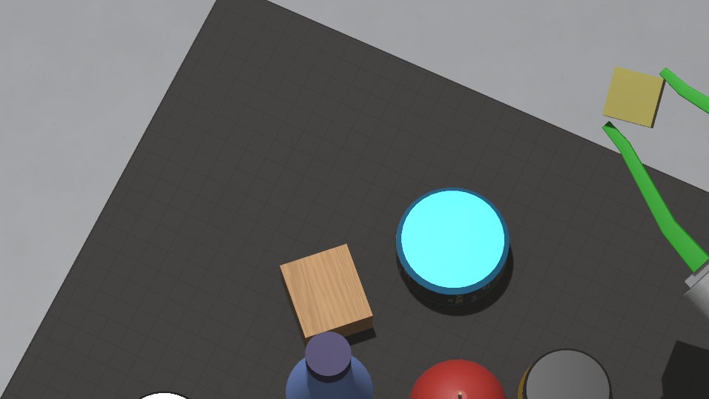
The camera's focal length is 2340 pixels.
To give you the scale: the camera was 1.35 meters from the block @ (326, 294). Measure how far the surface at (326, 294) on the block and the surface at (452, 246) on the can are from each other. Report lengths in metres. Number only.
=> 0.08
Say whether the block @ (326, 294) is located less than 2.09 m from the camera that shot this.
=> Yes
